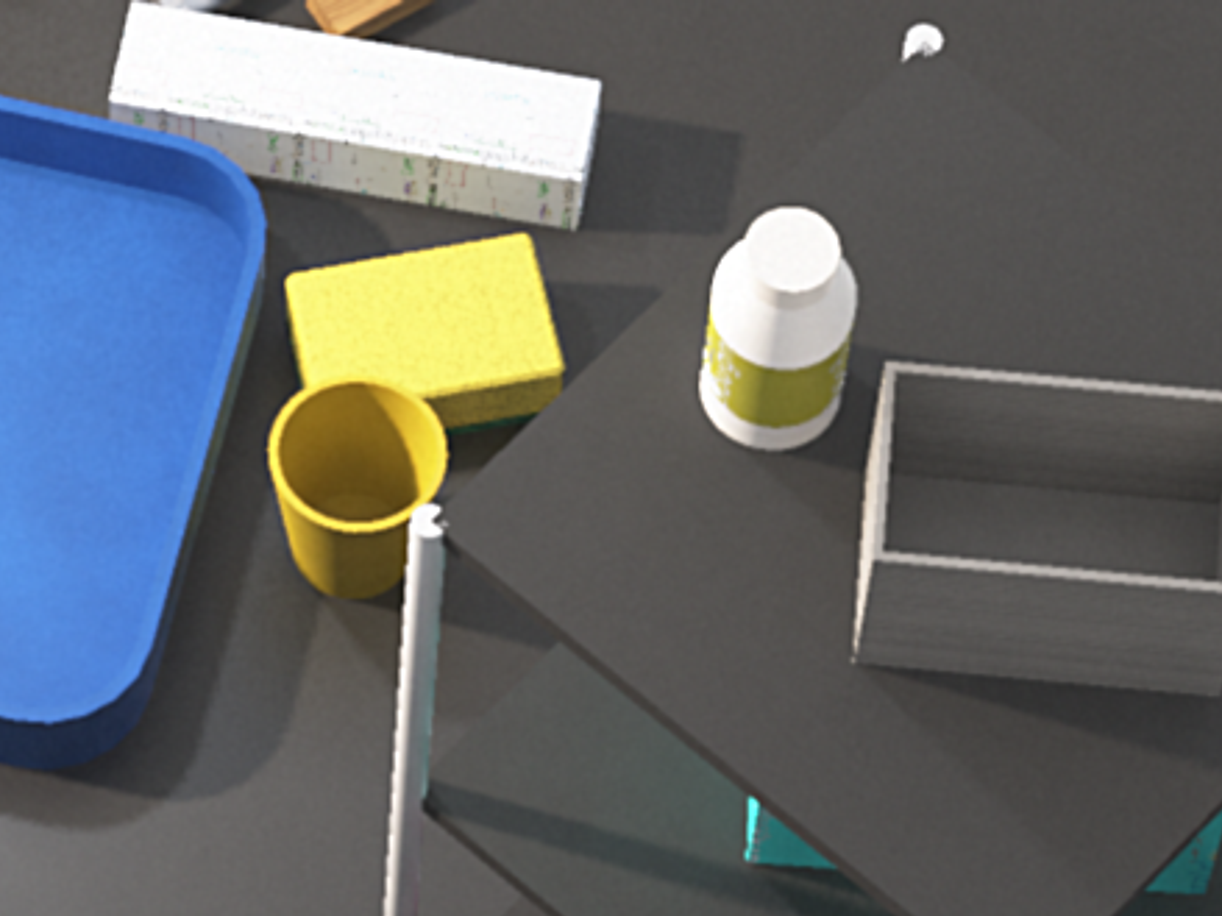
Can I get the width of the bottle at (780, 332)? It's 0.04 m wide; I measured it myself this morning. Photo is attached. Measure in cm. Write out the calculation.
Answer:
True size = 4.0 cm (your figure)
No estimate is needed, so the answer is 4.0 cm.
